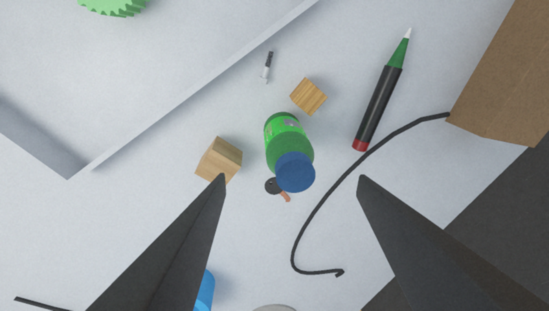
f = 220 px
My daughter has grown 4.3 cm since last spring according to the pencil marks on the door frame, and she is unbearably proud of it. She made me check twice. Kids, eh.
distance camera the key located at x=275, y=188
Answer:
Roughly 28.4 cm from the viewpoint.
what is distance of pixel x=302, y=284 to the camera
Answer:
38.8 cm or so.
